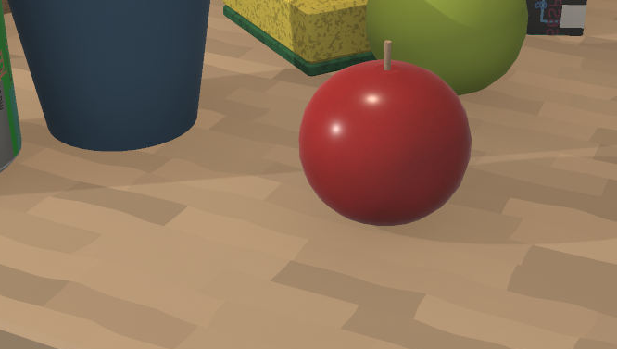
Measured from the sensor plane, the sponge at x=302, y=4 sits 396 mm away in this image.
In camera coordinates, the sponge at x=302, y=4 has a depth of 396 mm.
